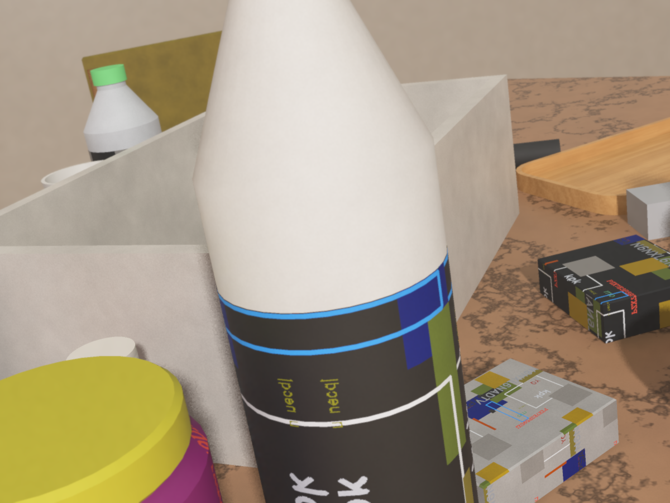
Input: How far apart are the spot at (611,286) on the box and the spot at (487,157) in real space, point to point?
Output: 0.162 m
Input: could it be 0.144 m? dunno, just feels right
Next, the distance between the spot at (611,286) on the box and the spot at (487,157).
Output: 0.162 m
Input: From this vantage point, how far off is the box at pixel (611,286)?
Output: 0.514 m
